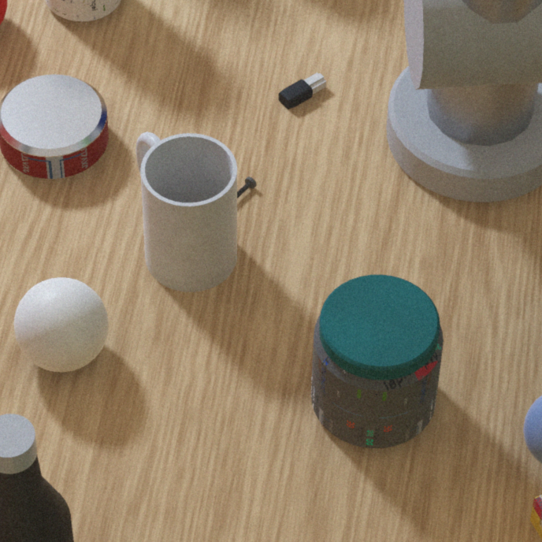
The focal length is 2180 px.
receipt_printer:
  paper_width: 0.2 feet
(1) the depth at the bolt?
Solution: 5.4 feet
